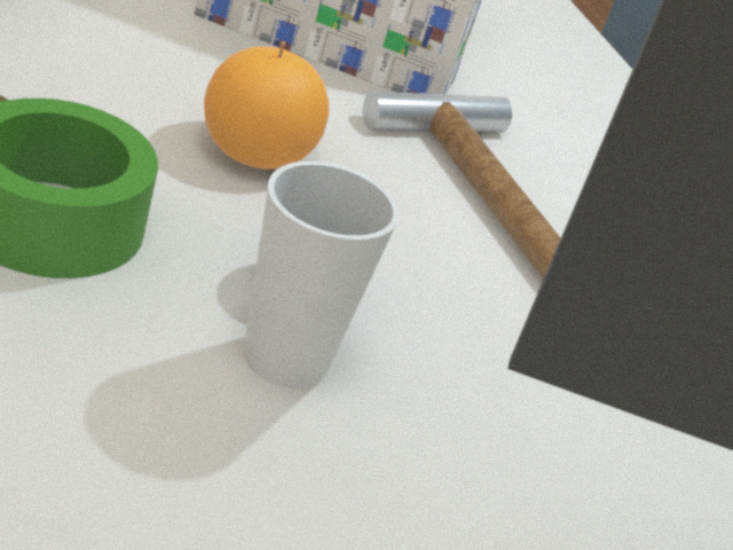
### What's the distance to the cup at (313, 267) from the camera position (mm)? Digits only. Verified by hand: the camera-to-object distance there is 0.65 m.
650

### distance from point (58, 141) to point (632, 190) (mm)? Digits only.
399

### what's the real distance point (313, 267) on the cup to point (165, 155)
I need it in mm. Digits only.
240

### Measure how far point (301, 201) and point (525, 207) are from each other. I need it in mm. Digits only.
223

